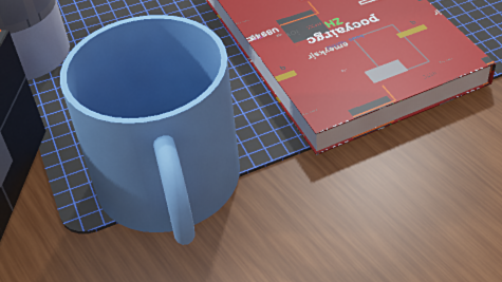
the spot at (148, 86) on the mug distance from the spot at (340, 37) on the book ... 134 mm
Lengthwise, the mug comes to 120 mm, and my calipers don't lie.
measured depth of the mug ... 438 mm
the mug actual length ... 120 mm
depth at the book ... 504 mm
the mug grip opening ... 80 mm
